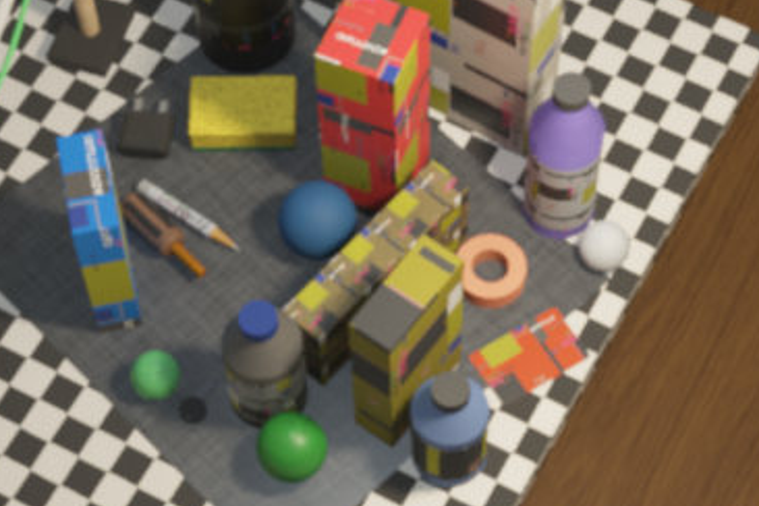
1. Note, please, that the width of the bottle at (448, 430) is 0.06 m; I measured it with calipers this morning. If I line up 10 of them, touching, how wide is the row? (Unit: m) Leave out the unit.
0.6
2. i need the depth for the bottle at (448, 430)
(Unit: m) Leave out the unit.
1.78
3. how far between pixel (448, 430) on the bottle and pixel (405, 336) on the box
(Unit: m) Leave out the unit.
0.1
